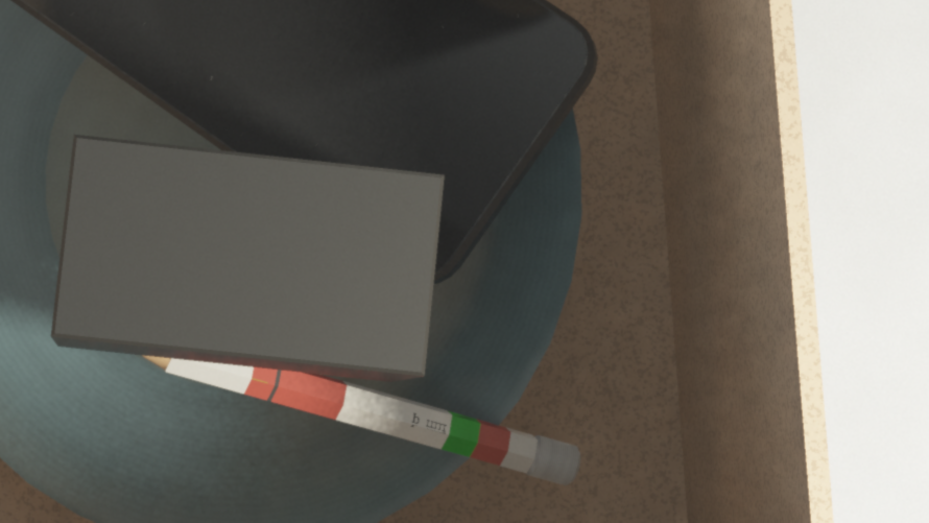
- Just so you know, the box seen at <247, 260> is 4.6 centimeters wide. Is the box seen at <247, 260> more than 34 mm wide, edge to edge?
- yes
